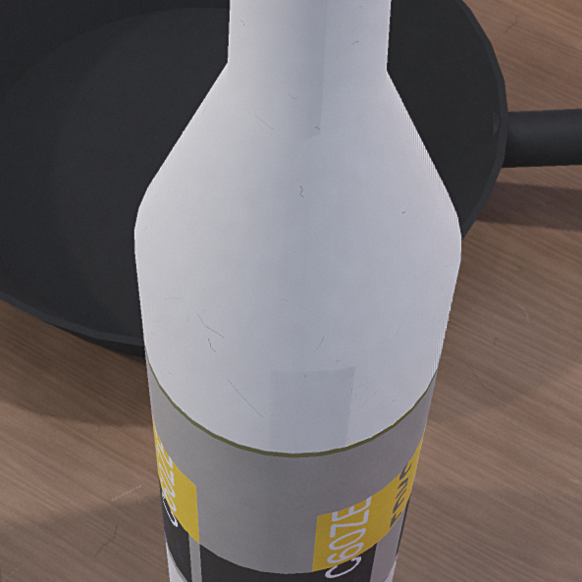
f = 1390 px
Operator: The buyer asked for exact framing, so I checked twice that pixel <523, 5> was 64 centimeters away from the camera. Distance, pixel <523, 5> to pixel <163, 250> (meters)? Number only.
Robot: 0.382
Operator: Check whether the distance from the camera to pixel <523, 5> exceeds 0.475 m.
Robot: yes
